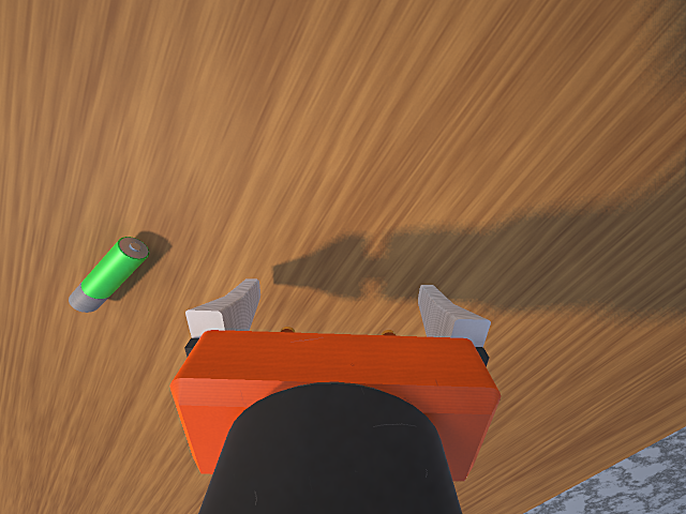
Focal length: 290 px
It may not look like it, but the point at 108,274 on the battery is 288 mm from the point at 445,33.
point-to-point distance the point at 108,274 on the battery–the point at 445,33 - 288 mm.
